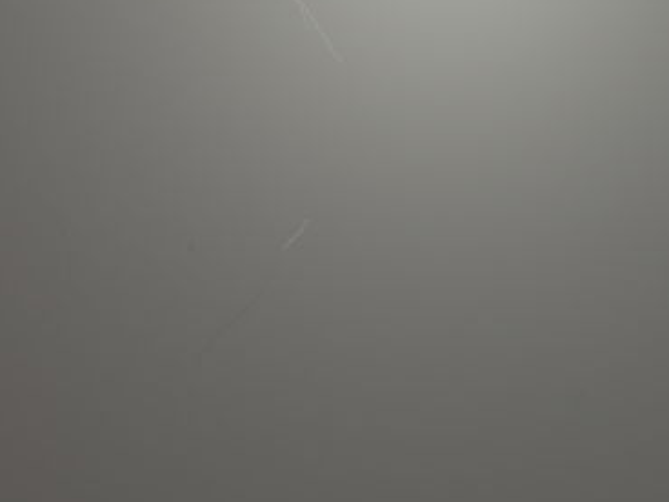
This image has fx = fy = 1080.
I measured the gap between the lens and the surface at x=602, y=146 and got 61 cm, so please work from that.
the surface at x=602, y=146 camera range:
61 cm
